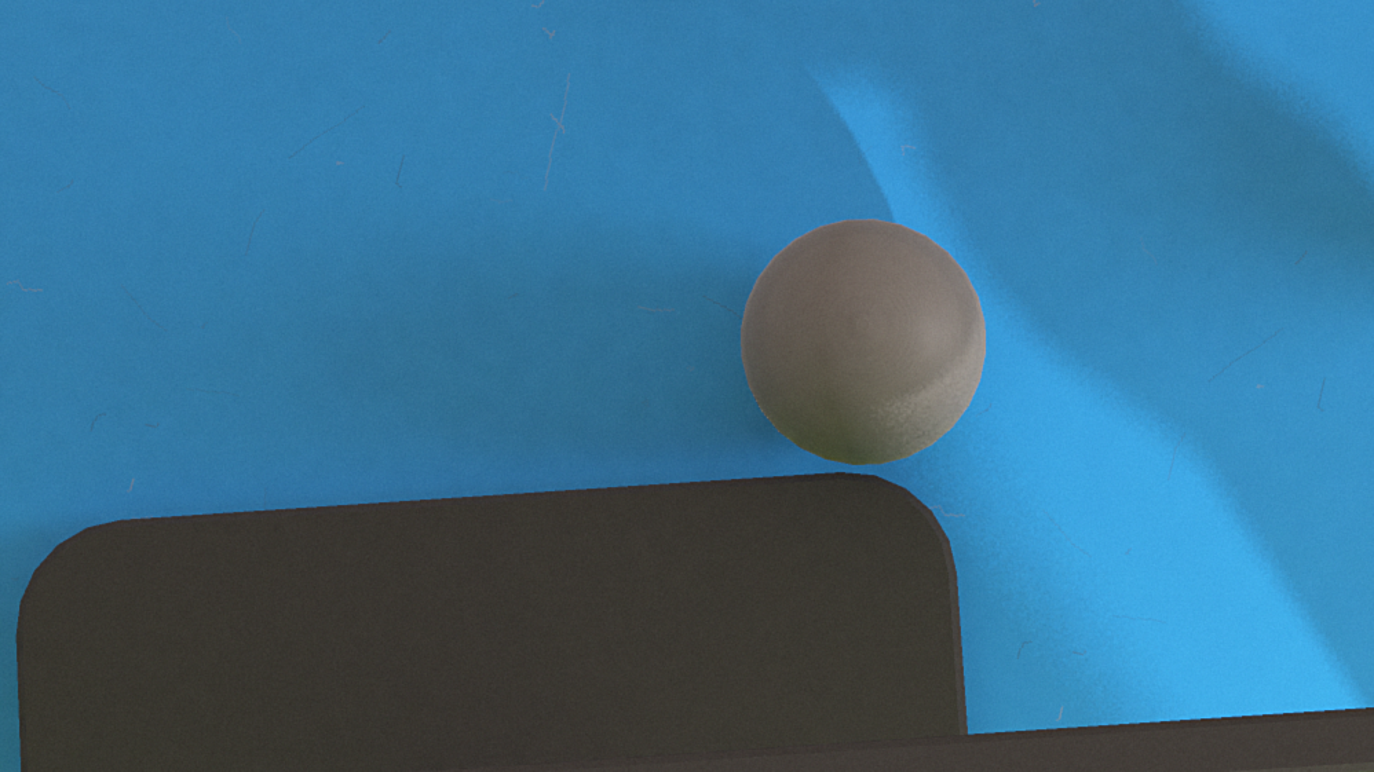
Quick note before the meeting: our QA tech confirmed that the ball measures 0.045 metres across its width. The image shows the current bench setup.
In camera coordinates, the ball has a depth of 0.777 metres.
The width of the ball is 0.045 metres.
